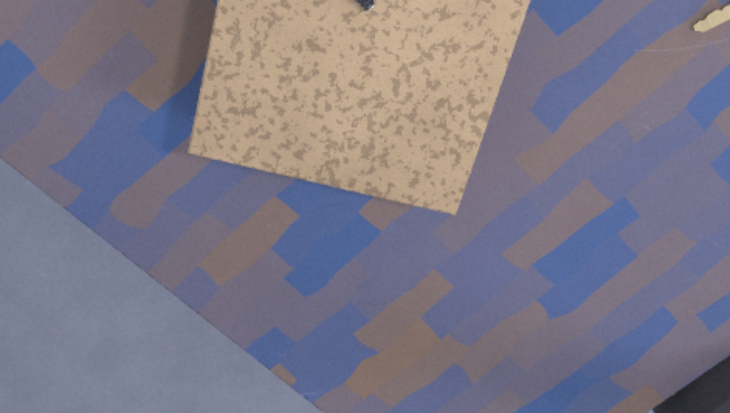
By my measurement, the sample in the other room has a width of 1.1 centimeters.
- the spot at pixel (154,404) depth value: 117.4 centimeters
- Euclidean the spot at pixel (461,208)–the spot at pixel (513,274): 4 centimeters
